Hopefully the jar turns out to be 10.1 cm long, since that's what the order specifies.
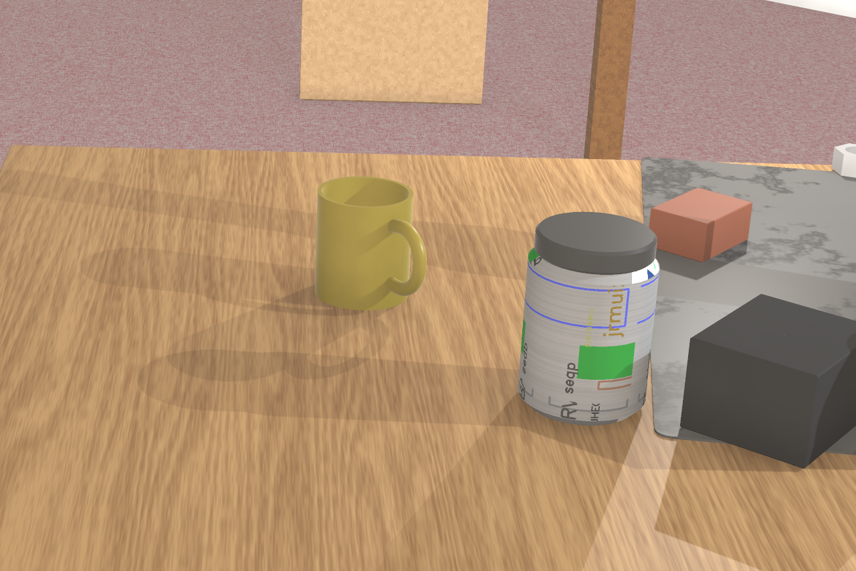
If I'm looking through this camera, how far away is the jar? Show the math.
Physical span ≈ 13.6 cm
Opposite edges: (581, 425), (597, 213)
Span in pixels = √((597 - 581)² + (425 - 213)²) = 213 px
Focal length ≈ 1790 px
Distance = focal length × physical span / span in pixels = 1790 × 13.6 / 213 = 114.3 cm
